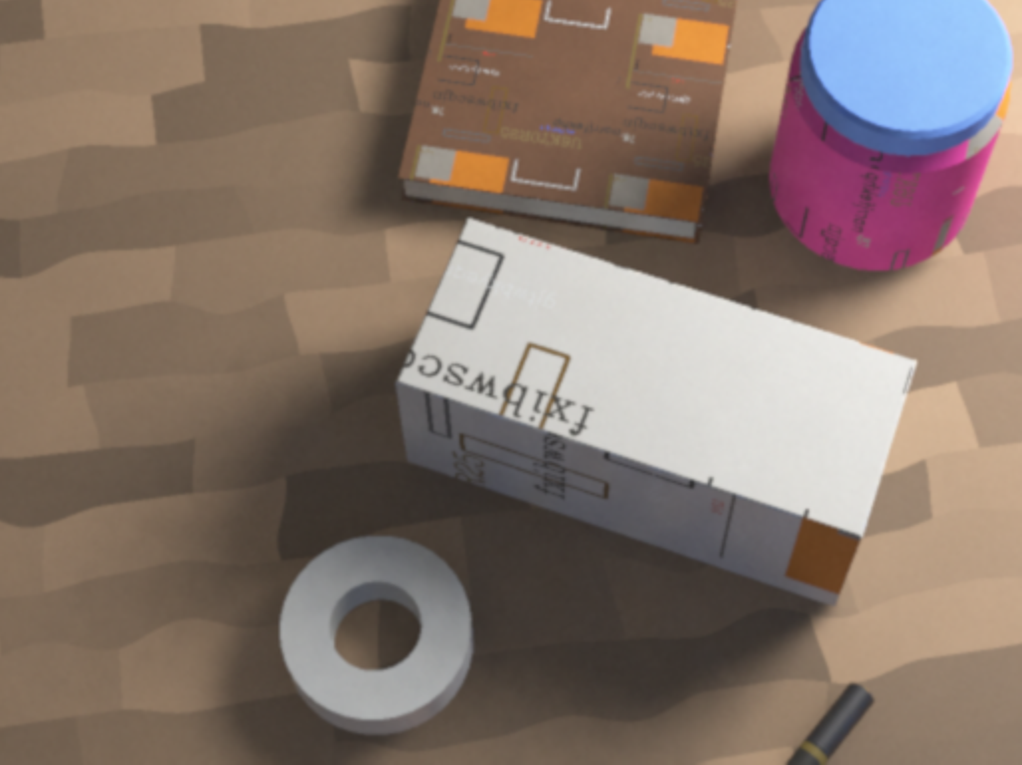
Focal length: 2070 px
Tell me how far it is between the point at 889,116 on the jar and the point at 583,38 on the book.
157 mm
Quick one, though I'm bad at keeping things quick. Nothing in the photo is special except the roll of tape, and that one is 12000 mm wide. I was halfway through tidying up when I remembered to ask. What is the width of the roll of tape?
12000 mm can't be right. It looks like about 65 mm.
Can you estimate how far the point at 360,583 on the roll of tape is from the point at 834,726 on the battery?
168 mm
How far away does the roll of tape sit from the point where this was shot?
716 mm
